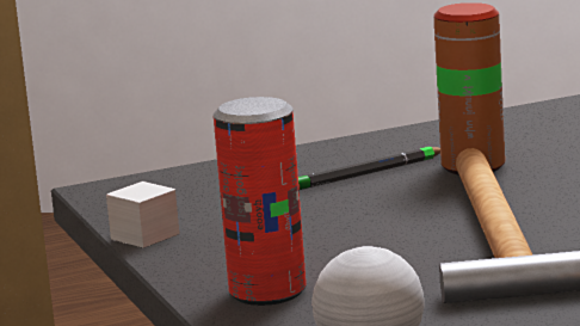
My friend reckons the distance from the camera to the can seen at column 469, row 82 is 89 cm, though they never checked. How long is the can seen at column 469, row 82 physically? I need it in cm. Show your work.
Depth ≈ 150.6 cm
Endpoints: (465, 2), (472, 147)
Size in pixels = sqrt((472 - 465)^2 + (147 - 2)^2) = 145 px
Focal length ≈ 1860 px
Real size = depth * size in pixels / focal length = 150.6 * 145 / 1860 = 11.7 cm
